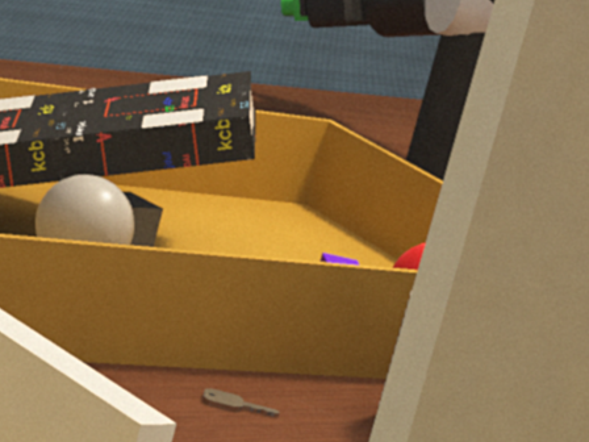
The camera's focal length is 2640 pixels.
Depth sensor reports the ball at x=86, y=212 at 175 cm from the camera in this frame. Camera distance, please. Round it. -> 175 cm.
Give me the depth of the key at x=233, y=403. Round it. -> 159 cm.
